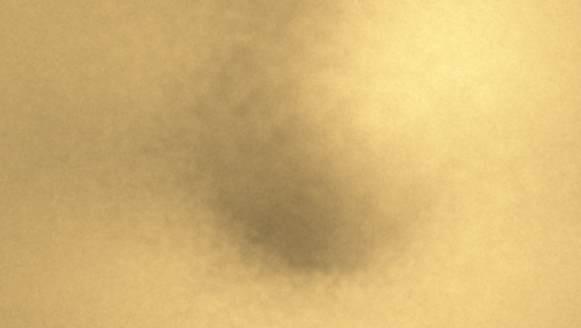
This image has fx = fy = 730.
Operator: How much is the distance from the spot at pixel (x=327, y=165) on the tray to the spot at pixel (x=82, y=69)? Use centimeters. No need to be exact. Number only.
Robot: 5
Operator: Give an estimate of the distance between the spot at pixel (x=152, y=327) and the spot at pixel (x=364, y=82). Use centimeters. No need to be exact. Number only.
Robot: 7
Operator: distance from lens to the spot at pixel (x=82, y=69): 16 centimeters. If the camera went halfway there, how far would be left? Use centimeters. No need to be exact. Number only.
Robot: 8
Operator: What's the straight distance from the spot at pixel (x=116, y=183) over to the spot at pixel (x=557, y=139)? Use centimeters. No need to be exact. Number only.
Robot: 10
